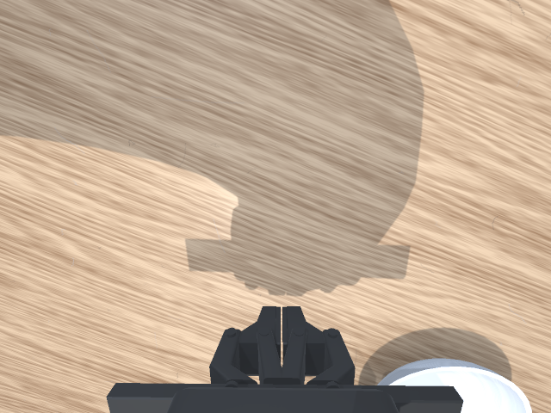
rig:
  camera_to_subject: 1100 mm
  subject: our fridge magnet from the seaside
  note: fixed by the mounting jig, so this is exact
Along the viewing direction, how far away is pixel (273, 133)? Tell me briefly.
Depth: 127 mm.
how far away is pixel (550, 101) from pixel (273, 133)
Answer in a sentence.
The distance is about 131 mm.
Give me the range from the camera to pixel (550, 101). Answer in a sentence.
That's 114 mm.
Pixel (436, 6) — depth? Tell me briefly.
106 mm, roughly.
